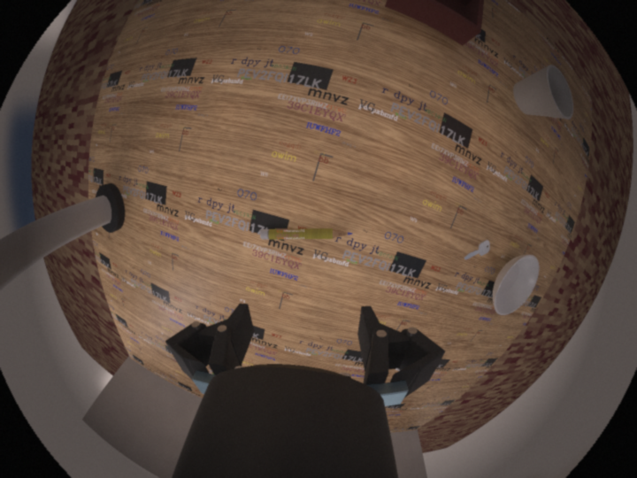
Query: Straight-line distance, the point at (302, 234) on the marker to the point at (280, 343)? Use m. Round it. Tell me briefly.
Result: They're about 0.2 meters apart.
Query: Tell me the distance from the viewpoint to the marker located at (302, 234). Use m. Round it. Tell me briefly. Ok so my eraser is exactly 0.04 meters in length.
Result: That's 0.25 meters.
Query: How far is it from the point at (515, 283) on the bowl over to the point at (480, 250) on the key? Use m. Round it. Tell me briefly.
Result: approx 0.14 meters
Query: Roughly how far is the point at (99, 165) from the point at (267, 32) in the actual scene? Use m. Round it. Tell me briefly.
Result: About 0.38 meters.
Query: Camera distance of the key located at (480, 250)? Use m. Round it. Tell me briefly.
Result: Roughly 0.25 meters from the viewpoint.
